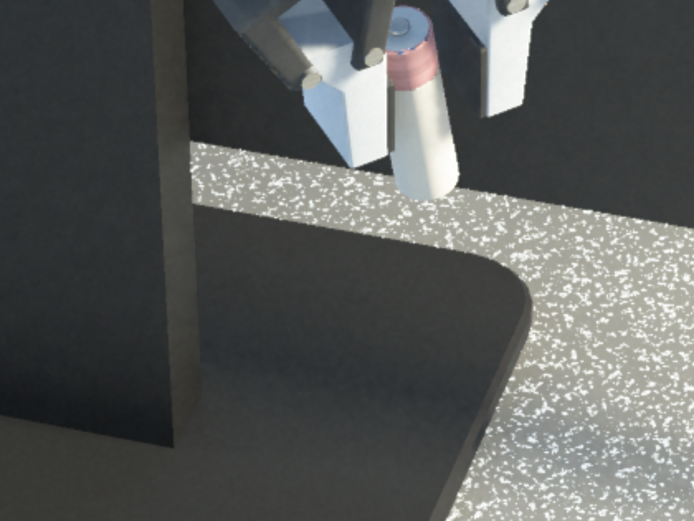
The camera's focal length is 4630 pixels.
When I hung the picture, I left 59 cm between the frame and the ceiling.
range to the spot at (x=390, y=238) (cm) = 143
